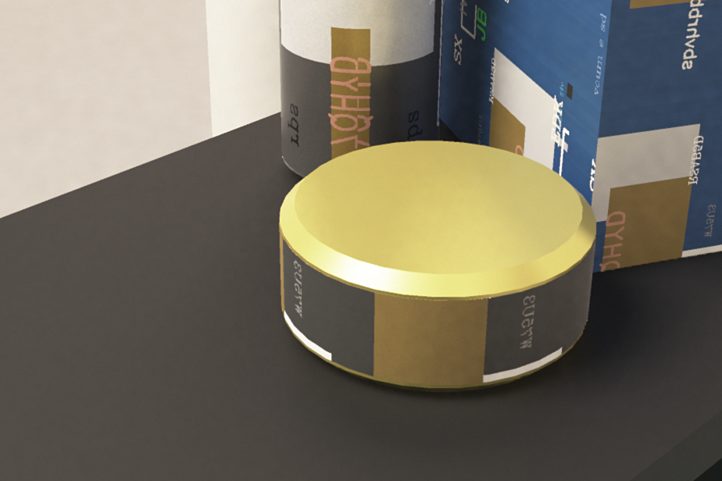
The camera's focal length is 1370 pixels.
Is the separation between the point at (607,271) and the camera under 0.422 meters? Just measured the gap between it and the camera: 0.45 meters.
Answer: no
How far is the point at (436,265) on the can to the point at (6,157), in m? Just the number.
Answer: 3.504
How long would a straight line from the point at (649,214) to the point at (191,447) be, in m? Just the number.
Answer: 0.171
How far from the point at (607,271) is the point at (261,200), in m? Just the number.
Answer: 0.126
